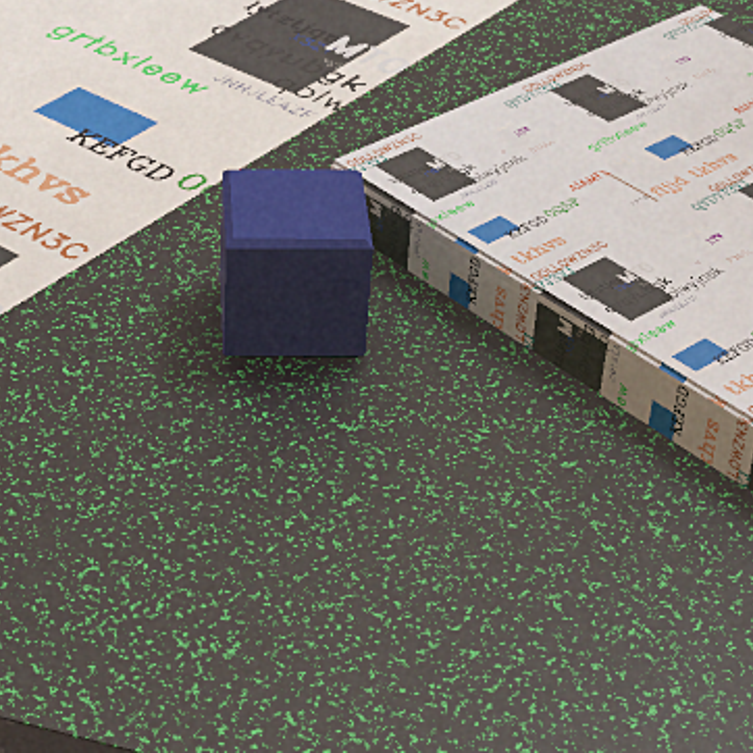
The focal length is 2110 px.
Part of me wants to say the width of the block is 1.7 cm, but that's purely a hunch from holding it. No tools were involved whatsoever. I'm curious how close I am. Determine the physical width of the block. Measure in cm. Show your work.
Depth ~ 41.4 cm
Edge pixels: (221, 263), (371, 263)
Size in pixels = 371 - 221 = 150 px
Physical size = depth * size in pixels / focal length = 41.4 * 150 / 2110 = 2.9 cm
